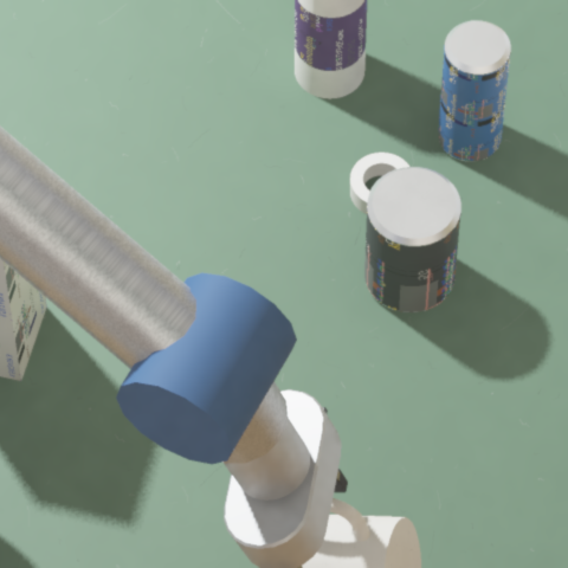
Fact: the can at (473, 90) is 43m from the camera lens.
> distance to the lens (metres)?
Roughly 2.47m. The 43m figure must have the wrong number or unit.
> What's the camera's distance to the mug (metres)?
2.1m
